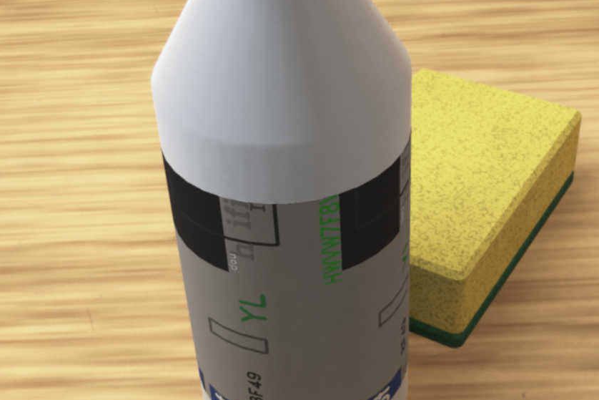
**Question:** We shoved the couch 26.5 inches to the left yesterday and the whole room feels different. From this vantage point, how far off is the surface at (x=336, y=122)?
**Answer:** Somewhere near 9.6 inches.

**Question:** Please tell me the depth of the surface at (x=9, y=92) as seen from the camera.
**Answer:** Somewhere near 19.3 inches.

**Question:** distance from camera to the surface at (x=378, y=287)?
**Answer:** It's roughly 11.1 inches from the lens.

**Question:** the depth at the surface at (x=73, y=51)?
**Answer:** Its depth is about 20.4 inches.

